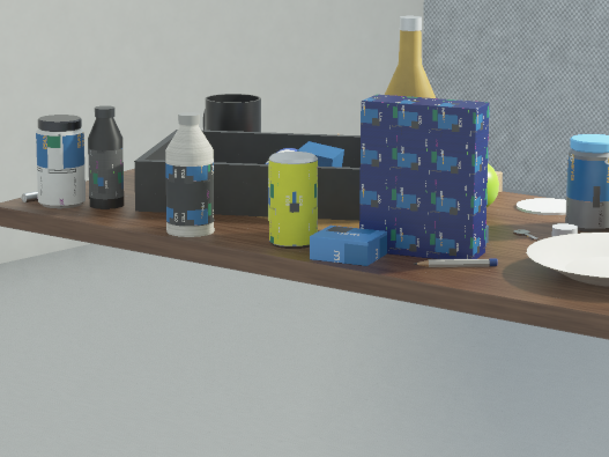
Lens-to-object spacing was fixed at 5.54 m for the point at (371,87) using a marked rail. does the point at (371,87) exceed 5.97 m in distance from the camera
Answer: no
